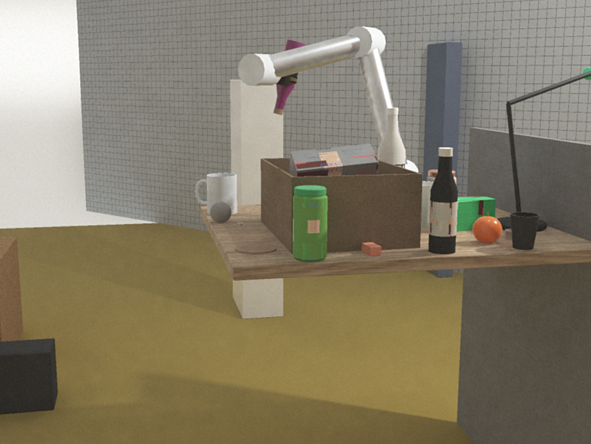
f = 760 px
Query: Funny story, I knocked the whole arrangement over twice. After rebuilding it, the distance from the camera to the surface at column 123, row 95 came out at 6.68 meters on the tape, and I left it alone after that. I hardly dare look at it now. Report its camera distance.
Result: 6.68 meters
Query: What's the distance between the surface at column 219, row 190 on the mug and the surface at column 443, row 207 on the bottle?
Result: around 0.77 meters
